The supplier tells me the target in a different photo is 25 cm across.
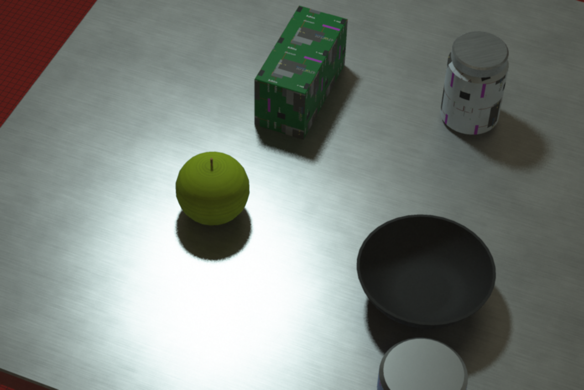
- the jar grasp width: 7 cm
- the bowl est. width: 14 cm
